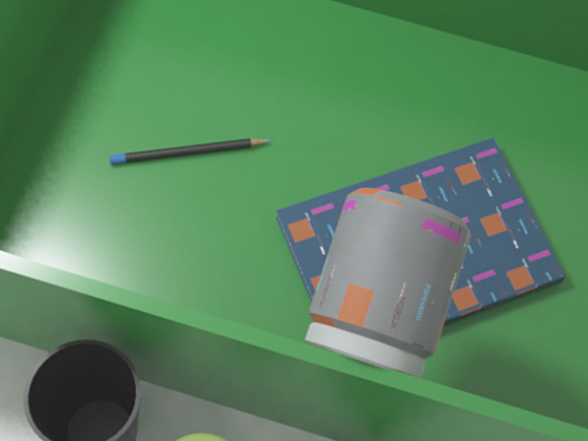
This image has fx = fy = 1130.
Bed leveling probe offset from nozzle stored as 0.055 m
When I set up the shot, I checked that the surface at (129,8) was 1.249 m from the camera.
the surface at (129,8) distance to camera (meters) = 1.249
